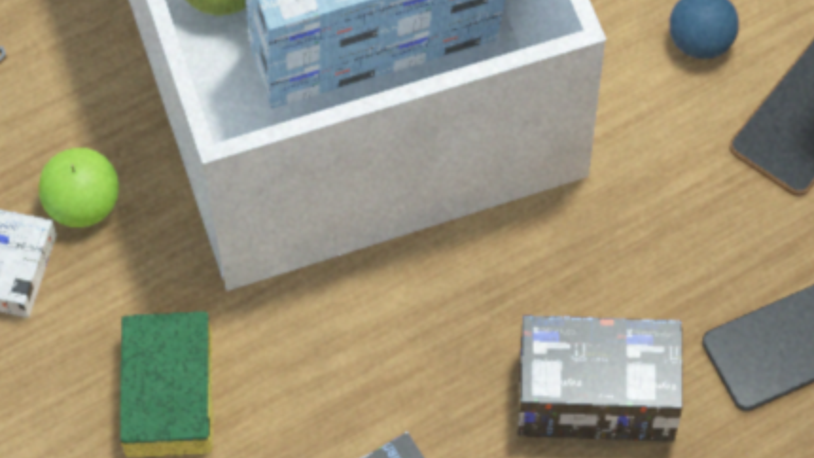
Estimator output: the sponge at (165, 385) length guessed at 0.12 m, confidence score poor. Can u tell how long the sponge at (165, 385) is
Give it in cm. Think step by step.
Distance from the camera ≈ 184.5 cm
Edge pixels: (165, 313), (165, 455)
Size in the image = 455 − 313 = 142 px
Focal length ≈ 2470 px
Actual size = distance from the camera × size in the image ÷ focal length = 184.5 × 142 ÷ 2470 = 10.6 cm
